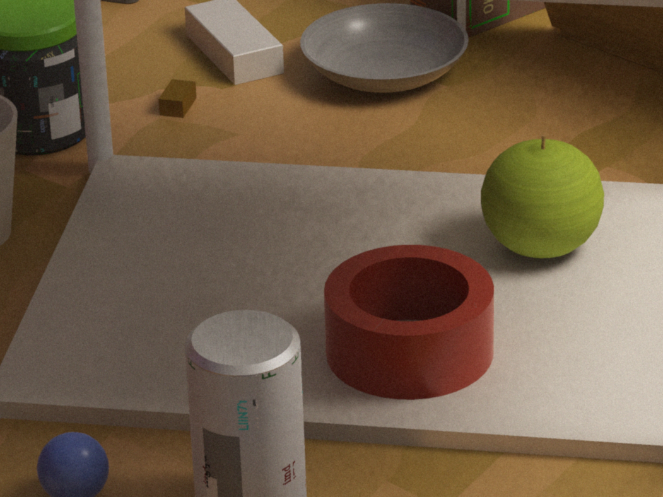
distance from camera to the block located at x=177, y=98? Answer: 194cm
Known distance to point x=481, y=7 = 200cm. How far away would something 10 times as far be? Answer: 2000cm
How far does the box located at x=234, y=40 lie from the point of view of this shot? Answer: 196cm
